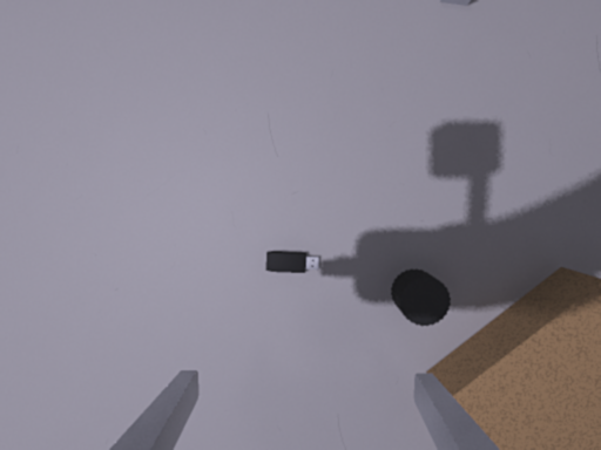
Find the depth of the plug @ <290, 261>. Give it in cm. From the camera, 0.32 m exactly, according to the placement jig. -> 32 centimetres
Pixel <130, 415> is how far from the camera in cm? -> 34.7 centimetres
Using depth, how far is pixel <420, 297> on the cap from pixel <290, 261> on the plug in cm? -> 11.9 centimetres
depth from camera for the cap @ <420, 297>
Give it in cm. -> 29.8 centimetres
